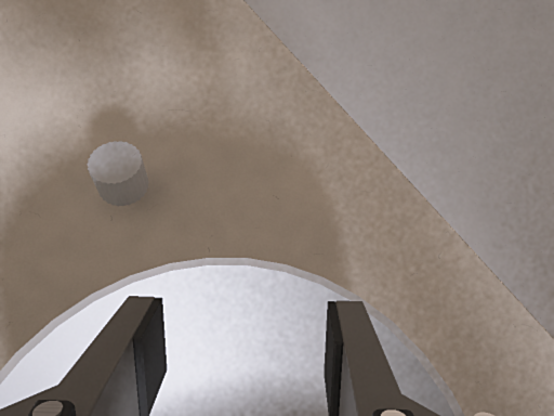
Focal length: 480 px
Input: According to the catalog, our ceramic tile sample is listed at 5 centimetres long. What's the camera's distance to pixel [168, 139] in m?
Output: 0.278 meters.
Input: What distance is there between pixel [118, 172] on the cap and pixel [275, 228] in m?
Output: 0.084 meters.
